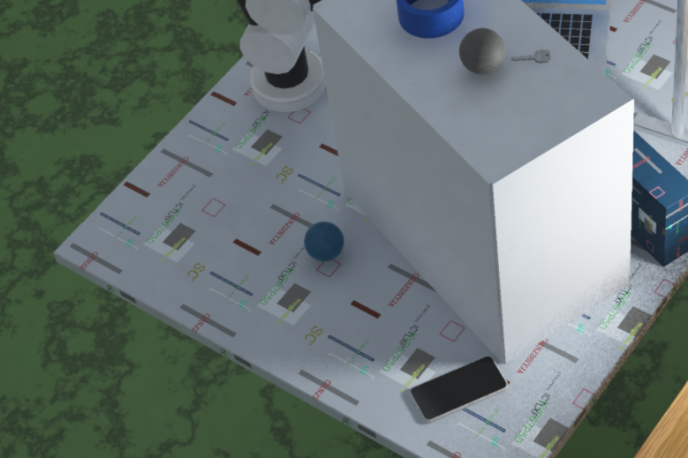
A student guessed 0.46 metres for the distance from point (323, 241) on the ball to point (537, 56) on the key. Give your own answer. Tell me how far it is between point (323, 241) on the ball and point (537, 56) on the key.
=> The distance is about 0.53 metres.
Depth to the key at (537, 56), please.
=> It's 2.59 metres away.
